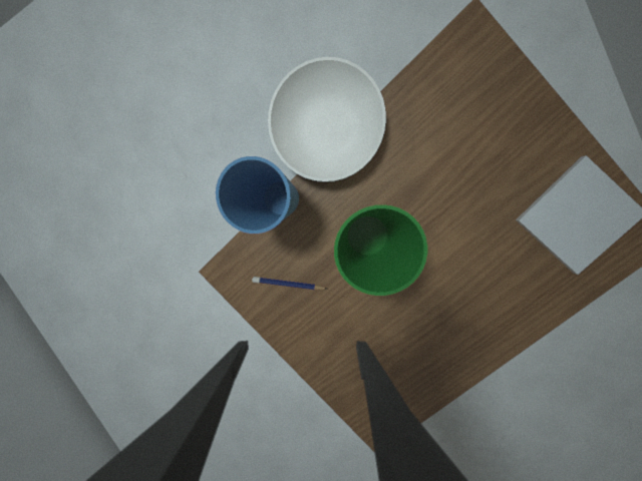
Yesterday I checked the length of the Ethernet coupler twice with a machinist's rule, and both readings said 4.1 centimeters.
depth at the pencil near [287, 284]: 33.8 centimeters
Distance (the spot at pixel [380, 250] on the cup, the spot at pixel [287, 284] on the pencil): 12.8 centimeters
